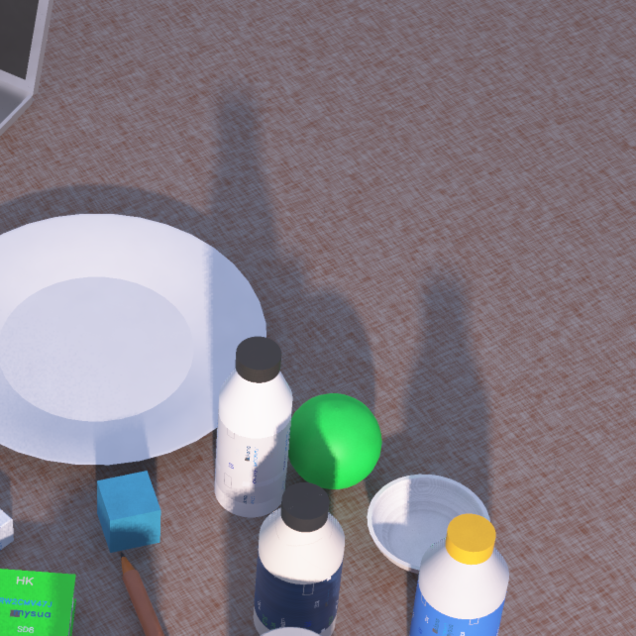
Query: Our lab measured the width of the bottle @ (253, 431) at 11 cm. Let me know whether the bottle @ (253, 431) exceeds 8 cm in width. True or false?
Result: True
